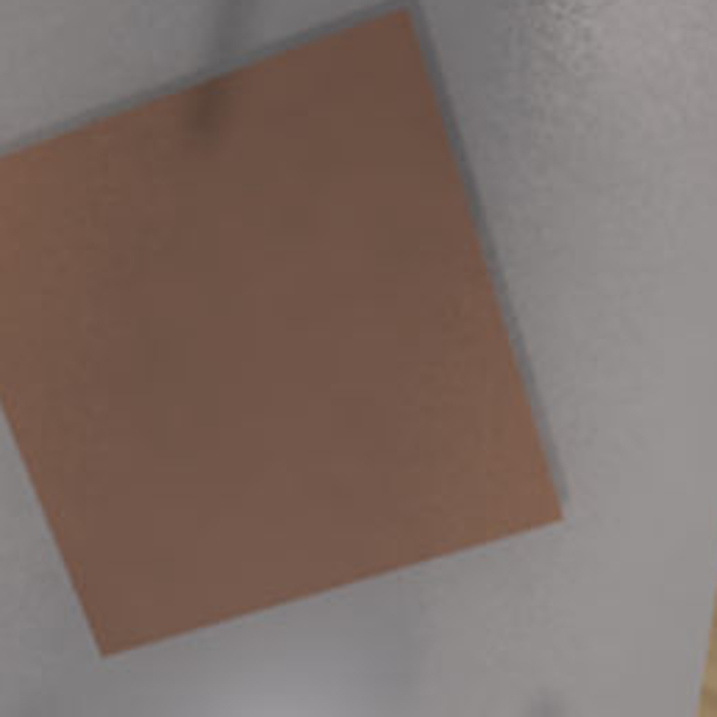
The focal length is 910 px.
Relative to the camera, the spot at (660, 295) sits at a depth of 190 millimetres.
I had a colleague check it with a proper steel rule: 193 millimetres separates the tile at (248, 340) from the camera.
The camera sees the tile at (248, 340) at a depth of 193 millimetres.
